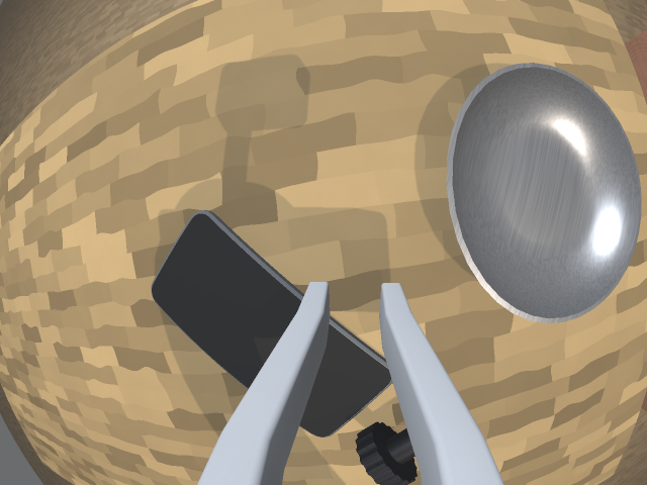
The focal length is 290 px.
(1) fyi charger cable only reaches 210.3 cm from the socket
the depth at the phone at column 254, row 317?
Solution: 16.4 cm
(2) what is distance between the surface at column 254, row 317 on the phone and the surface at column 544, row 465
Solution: 29.4 cm
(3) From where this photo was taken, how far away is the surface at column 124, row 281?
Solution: 18.5 cm
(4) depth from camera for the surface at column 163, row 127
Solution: 17.2 cm
